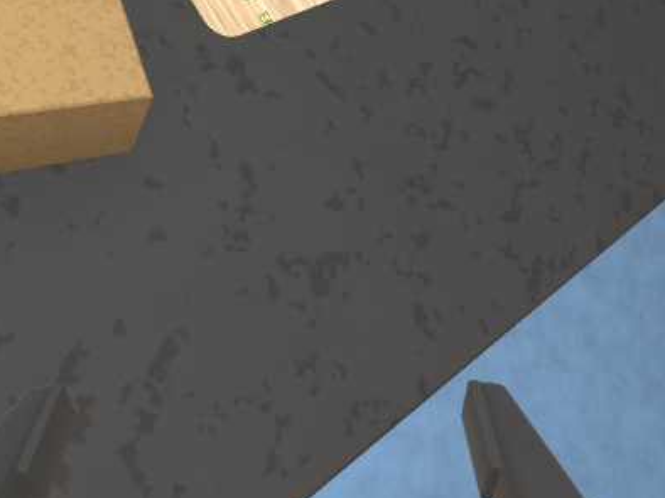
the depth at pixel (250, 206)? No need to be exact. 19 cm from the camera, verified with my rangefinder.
19 cm

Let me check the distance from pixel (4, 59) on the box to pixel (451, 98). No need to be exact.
16 cm

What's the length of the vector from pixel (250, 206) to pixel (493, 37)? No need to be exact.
14 cm

